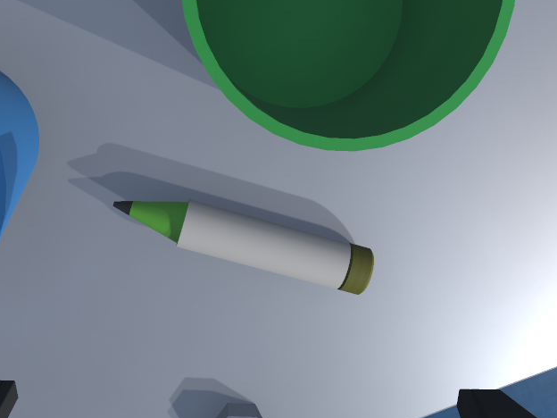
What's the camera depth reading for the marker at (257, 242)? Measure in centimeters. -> 23.5 cm
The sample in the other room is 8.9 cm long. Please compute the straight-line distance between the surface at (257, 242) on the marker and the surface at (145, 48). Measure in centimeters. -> 7.8 cm
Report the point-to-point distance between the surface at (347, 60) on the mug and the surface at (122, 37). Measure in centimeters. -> 7.8 cm
